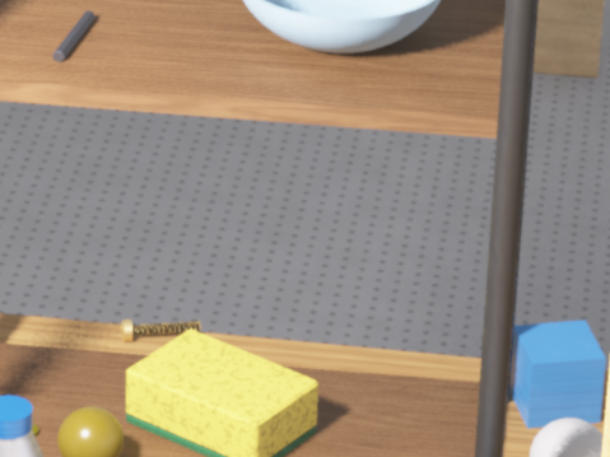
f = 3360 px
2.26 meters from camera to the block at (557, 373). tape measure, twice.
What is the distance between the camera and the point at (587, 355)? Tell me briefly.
The camera is 2.26 meters from the point at (587, 355).
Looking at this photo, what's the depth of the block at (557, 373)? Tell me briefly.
According to the information above, 2.26 meters.
